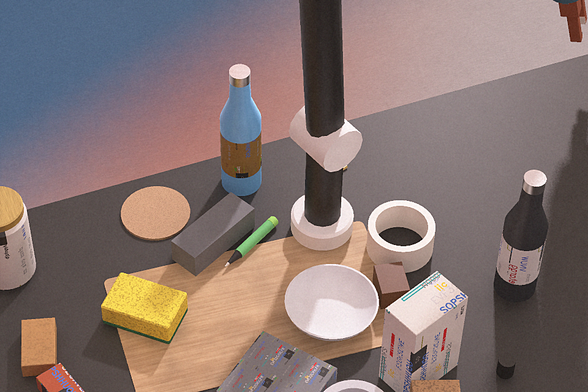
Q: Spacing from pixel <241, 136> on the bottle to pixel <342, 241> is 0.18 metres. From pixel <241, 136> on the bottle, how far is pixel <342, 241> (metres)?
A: 0.18 metres
